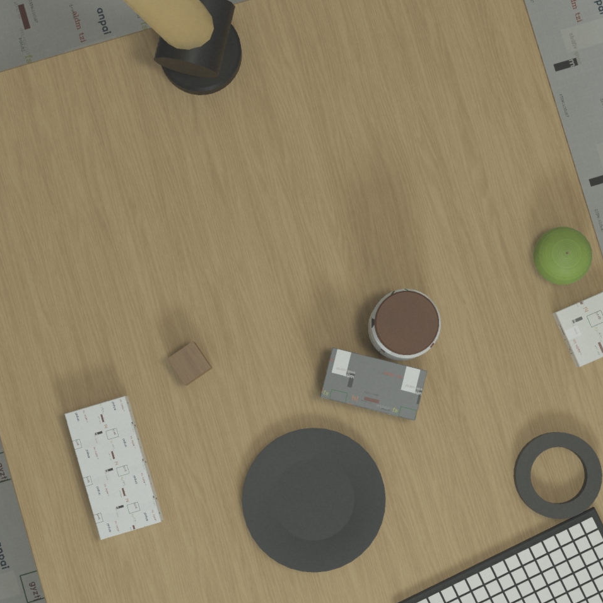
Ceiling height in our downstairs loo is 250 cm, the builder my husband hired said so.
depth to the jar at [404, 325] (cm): 205
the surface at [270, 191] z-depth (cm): 220
